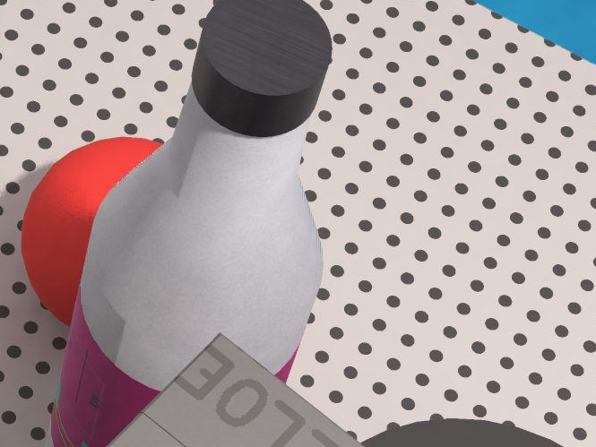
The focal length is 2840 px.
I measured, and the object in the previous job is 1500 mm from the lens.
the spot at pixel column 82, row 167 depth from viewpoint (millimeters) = 832
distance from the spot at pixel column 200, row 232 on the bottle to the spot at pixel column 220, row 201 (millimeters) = 13
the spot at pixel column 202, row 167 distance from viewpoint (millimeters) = 668
